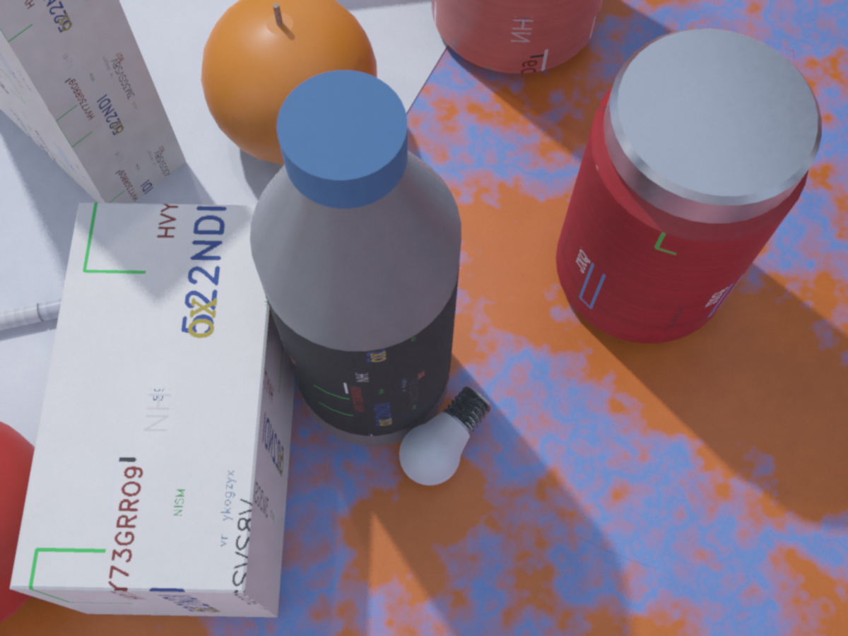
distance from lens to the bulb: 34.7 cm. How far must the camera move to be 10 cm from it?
24.7 cm
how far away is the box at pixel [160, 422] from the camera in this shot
29.6 cm
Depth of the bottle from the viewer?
24.2 cm
